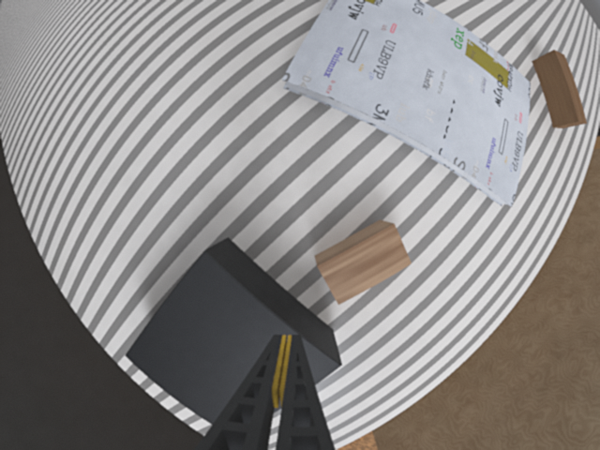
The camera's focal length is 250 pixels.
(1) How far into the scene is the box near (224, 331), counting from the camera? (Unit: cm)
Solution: 12.5 cm
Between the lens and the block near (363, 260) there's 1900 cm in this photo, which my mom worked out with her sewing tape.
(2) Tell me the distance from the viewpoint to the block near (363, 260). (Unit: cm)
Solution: Roughly 14 cm. The 1900 cm figure must have the wrong number or unit.
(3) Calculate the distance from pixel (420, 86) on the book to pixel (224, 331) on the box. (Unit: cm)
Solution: 20.4 cm
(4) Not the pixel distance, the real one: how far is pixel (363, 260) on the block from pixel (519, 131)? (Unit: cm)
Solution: 18.7 cm
